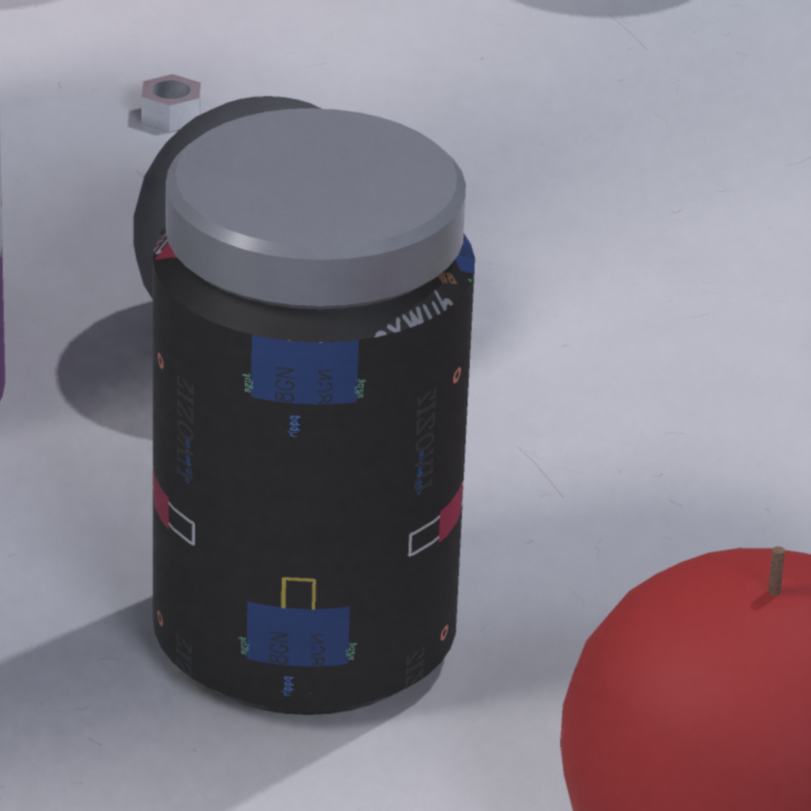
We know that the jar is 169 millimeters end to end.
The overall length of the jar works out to 169 millimeters.
